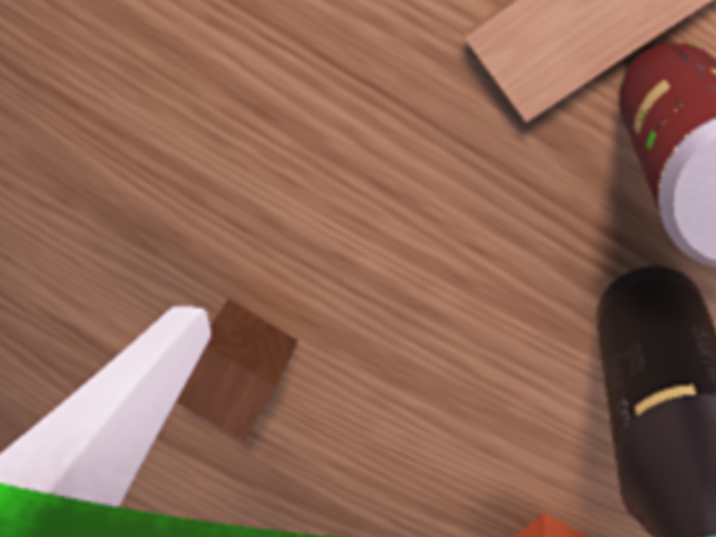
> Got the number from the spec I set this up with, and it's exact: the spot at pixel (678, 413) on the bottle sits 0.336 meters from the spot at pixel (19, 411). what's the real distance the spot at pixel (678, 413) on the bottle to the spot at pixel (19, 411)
It's 0.336 meters.
